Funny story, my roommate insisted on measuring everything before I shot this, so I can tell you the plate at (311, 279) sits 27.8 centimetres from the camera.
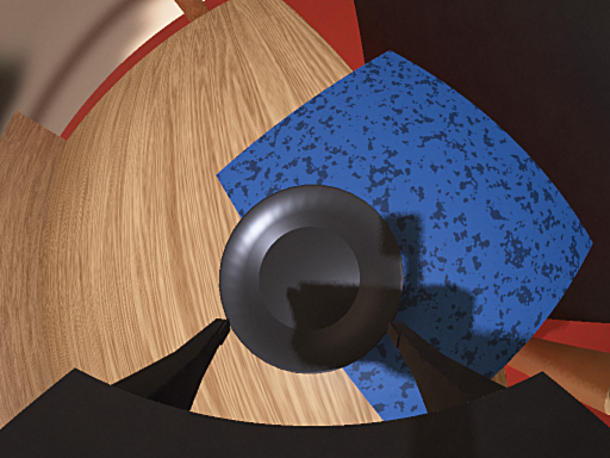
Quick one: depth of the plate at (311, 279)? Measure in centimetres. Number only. 27.8
